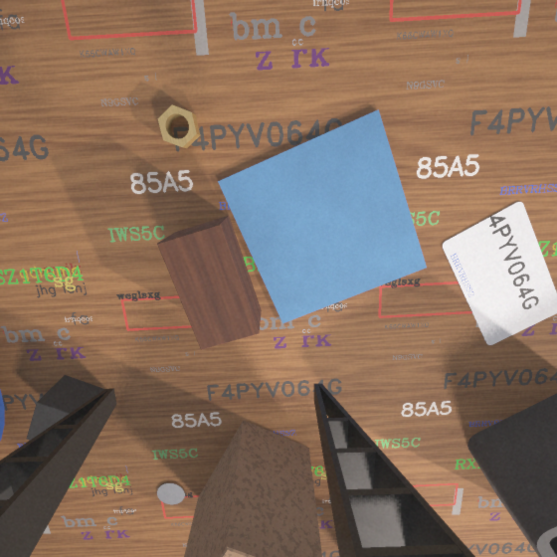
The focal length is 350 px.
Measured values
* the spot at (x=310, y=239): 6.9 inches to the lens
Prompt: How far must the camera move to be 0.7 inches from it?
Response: That would be 6.2 inches.

